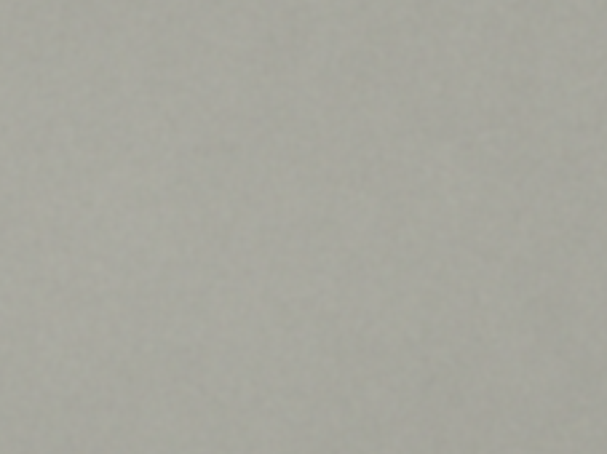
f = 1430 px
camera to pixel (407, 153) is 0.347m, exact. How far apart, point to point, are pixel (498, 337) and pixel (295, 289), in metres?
0.053

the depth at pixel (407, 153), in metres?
0.347

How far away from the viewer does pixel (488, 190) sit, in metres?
0.35

